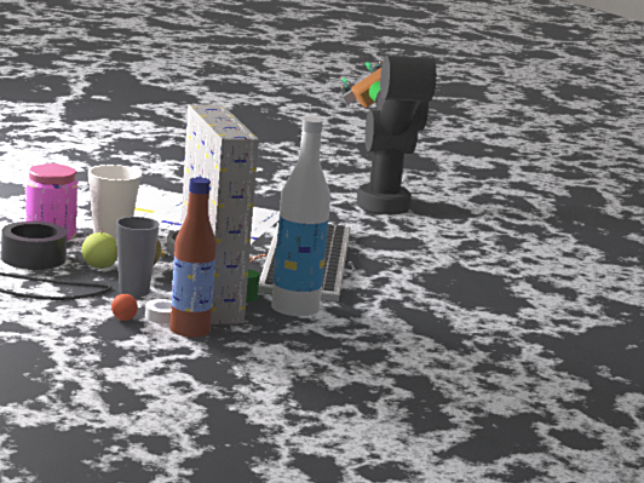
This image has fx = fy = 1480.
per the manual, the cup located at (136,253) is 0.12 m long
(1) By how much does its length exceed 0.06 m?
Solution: 0.06 m
